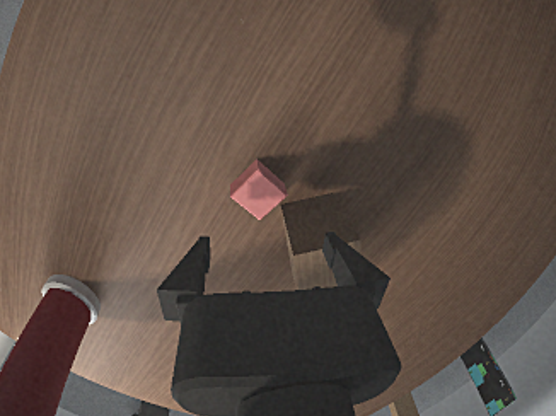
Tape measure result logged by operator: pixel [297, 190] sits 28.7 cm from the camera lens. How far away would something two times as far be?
57.4 cm
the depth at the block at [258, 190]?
around 25.2 cm
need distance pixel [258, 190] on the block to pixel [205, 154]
around 5.9 cm
